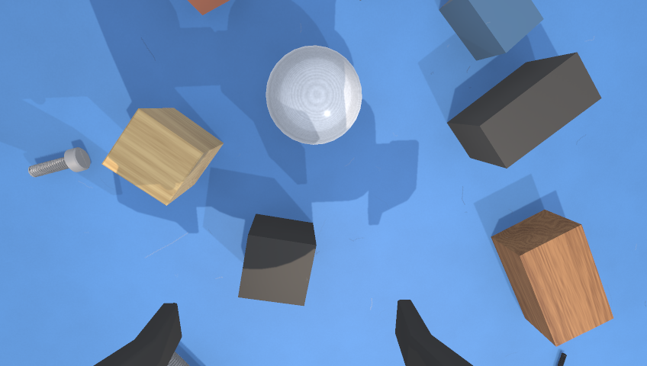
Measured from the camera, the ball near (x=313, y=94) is 13 centimetres away.
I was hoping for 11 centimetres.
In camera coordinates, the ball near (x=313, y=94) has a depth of 13 centimetres.
